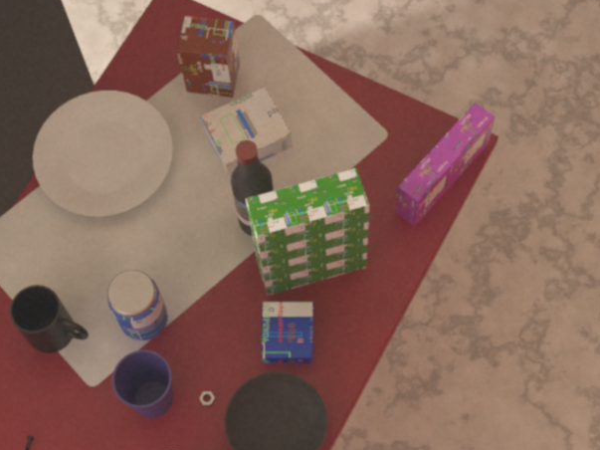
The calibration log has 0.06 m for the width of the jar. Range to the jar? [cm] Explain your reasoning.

True span: about 6.0 cm (your figure)
Endpoints: (115, 316), (159, 293)
Apparent span = sqrt((159 - 115)^2 + (316 - 293)^2) = 50 px
Focal length: about 1170 px
Distance from the camera = focal length * true span / apparent span = 1170 * 6.0 / 50 = 140.4 cm
